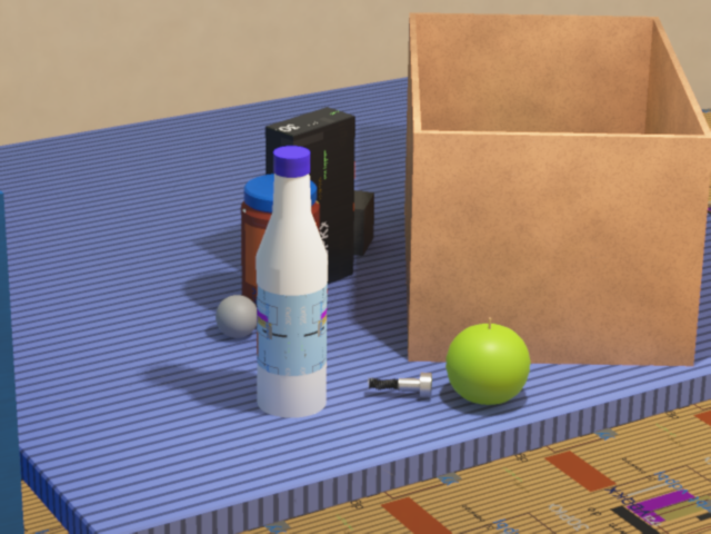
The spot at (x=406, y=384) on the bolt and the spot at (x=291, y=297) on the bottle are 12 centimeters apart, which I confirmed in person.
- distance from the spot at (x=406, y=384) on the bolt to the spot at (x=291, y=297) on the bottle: 12 centimeters
